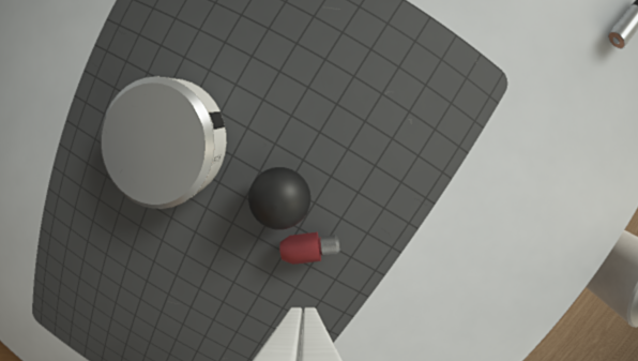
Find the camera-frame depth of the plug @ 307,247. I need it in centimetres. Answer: 22.4
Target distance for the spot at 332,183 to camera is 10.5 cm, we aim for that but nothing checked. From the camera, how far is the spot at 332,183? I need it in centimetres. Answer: 23.5
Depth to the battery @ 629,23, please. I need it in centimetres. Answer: 18.3
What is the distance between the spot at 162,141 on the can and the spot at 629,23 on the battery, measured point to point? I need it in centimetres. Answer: 37
